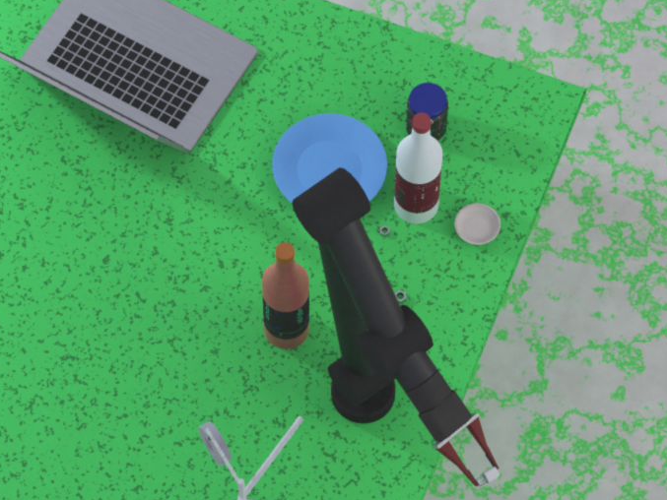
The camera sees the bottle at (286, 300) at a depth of 490 centimetres.
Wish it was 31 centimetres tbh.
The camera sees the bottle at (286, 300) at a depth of 490 centimetres.
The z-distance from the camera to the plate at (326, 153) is 523 centimetres.
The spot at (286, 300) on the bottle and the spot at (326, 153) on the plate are 41 centimetres apart.
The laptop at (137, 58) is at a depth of 530 centimetres.
